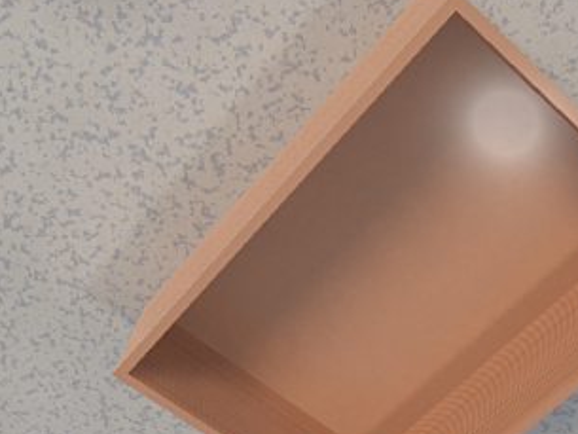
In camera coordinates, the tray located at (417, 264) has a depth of 0.252 meters.
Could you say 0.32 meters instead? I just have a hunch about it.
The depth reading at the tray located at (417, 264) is 0.252 meters.
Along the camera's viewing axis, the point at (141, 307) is 0.27 meters out.
